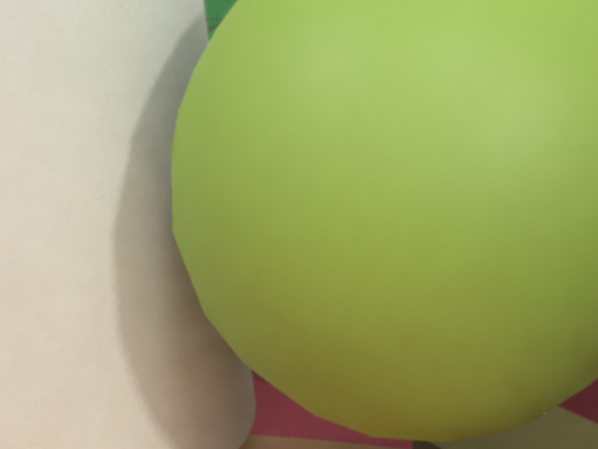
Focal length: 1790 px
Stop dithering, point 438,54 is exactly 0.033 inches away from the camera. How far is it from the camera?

I think there's been a mix-up: it looks like 9 inches, not 0.033 inches.

